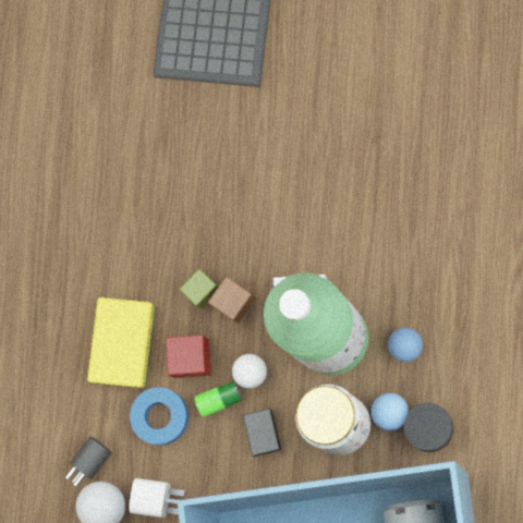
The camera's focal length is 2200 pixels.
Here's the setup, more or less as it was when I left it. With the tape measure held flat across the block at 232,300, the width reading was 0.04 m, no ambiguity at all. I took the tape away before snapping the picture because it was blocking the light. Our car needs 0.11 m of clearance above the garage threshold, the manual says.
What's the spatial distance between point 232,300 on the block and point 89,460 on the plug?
approx. 0.23 m

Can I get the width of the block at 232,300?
0.04 m

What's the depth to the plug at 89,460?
approx. 2.37 m

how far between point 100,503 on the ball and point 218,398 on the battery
approx. 0.17 m

